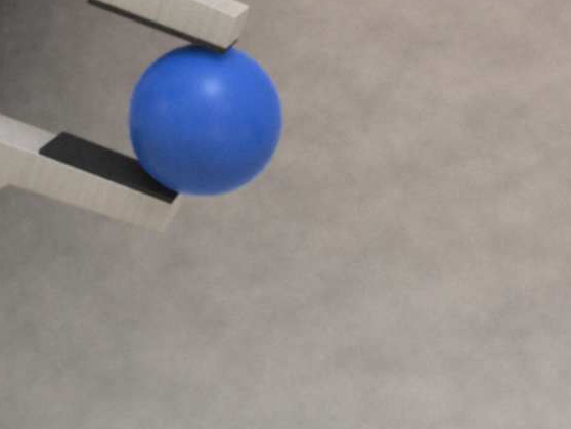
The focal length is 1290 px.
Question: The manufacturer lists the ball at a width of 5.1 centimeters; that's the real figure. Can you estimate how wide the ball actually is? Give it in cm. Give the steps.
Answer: Physical size ~ 5.1 cm (as stated)
Answer: 5.1 cm
